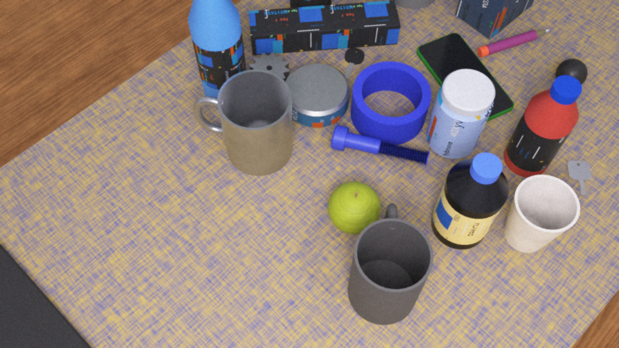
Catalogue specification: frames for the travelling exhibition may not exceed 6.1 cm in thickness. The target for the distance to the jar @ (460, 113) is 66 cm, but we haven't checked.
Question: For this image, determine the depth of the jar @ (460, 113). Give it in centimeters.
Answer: ~74 cm.

